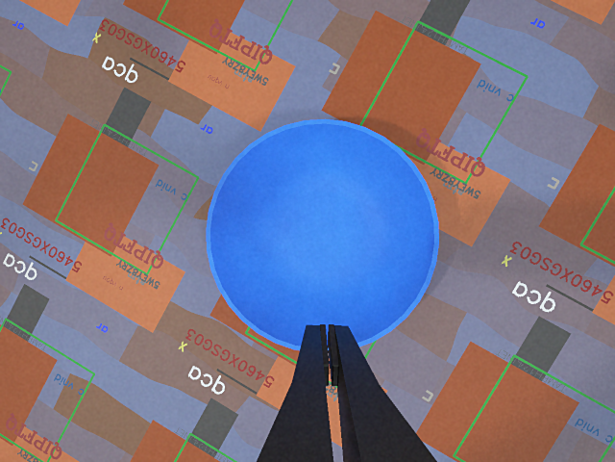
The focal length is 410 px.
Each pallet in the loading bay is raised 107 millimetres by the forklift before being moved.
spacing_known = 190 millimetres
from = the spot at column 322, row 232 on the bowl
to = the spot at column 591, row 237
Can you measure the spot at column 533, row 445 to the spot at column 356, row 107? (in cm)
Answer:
I get 27.7 cm.
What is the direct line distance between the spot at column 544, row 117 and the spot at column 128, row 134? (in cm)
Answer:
It comes to 31 cm.
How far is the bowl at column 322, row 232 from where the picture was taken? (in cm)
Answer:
30.6 cm from the camera.
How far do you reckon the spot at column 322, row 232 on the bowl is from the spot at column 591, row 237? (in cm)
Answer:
I get 19 cm.
